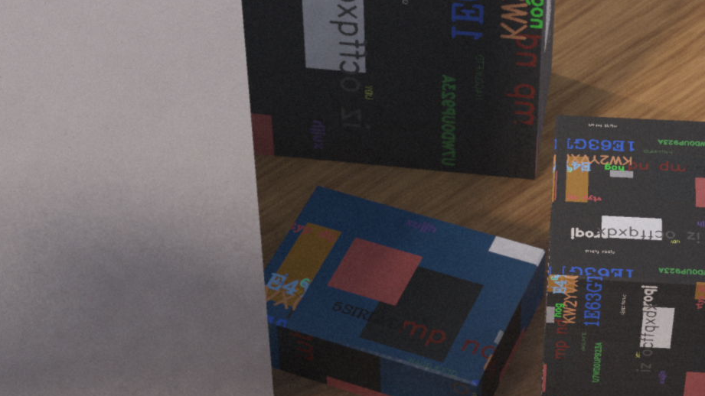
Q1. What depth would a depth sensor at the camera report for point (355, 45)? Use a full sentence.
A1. Point (355, 45) has a depth from the camera of 32 inches.

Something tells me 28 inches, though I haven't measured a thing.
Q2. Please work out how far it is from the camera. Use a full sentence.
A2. Point (355, 45) has a depth from the camera of 32 inches.

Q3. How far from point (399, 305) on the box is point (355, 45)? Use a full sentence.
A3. A straight line from point (399, 305) on the box to point (355, 45) would be 4.2 inches long.

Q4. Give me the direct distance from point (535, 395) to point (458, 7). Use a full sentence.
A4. Taking depth into account, point (535, 395) and point (458, 7) are 5.7 inches apart.

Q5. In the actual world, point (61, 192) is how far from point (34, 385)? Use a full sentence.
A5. Taking depth into account, point (61, 192) and point (34, 385) are 3.2 inches apart.

